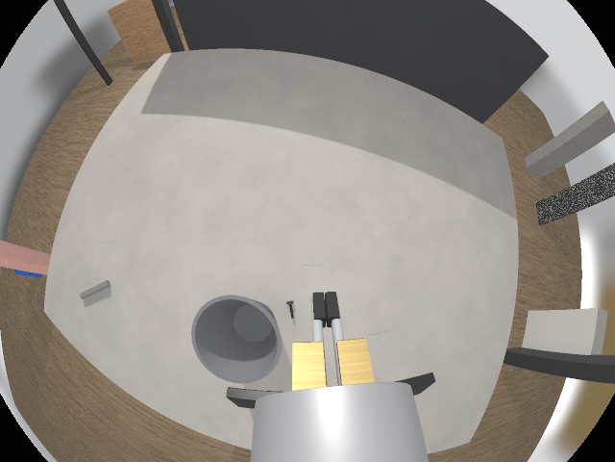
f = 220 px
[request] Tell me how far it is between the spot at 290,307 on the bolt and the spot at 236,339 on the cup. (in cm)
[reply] 6.3 centimetres
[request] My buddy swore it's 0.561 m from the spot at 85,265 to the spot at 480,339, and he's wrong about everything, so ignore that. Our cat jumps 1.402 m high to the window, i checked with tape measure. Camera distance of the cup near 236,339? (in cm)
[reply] 18.6 centimetres
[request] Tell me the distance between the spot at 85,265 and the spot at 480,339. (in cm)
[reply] 58.7 centimetres
